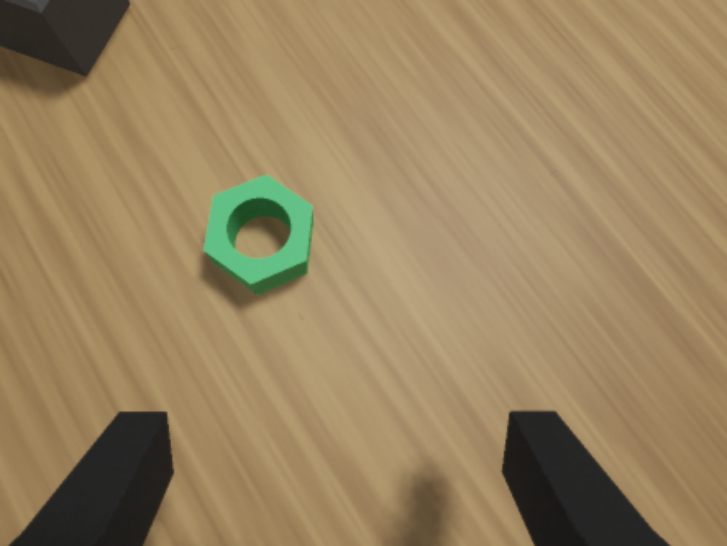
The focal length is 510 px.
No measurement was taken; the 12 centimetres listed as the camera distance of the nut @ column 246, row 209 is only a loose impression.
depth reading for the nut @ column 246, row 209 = 13 centimetres
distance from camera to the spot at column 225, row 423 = 13 centimetres
